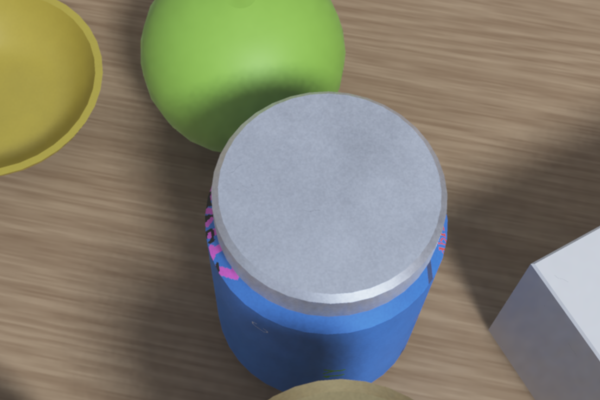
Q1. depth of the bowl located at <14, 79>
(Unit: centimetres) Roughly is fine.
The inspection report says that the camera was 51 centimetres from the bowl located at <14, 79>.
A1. 51

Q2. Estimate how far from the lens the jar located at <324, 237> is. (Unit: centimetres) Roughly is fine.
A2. 34

